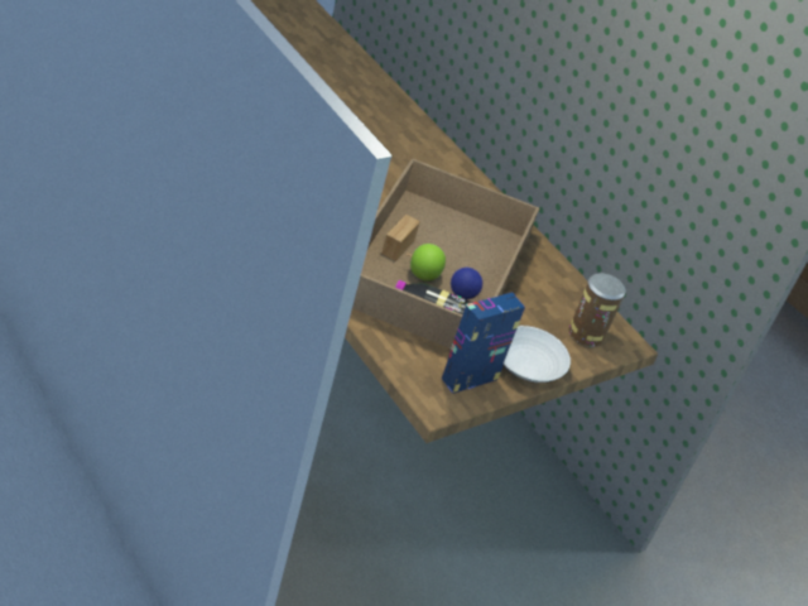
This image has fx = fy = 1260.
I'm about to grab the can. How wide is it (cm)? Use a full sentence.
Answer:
Measured across, the can comes to 6 cm.
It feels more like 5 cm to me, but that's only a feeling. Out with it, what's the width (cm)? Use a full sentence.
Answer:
The width across the can works out to 6 cm.
